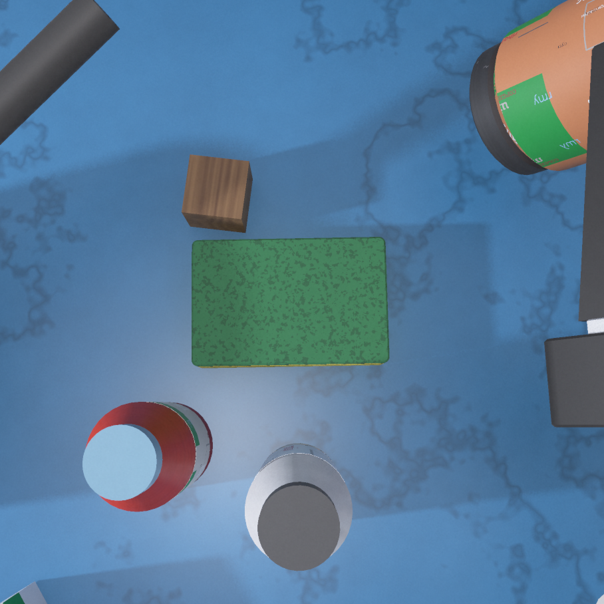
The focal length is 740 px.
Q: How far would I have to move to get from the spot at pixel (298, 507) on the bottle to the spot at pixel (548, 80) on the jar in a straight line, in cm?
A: 21
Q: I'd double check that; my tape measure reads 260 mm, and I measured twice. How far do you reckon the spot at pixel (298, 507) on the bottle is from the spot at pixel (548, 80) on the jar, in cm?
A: 26
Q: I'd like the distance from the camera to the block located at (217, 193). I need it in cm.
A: 49.6
